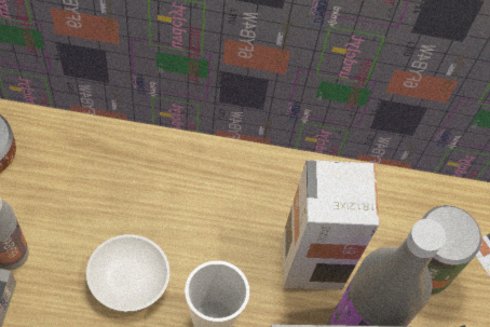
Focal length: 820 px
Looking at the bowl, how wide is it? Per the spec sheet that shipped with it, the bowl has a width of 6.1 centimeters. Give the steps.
Real size ≈ 6.1 cm (from the question)
Answer: 6.1 cm
